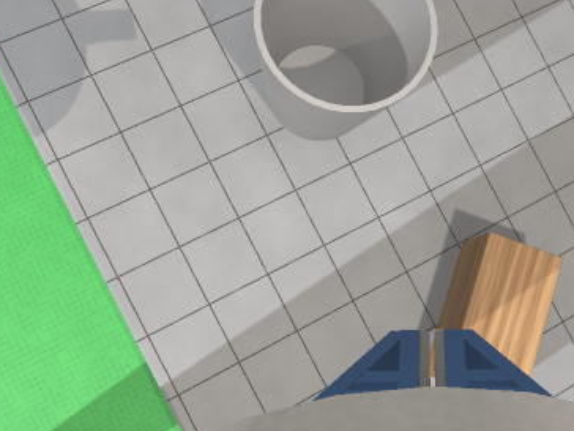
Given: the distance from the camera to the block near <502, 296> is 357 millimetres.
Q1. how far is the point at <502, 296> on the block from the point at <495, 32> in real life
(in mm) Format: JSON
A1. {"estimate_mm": 142}

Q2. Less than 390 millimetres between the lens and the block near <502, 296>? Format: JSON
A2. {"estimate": true}

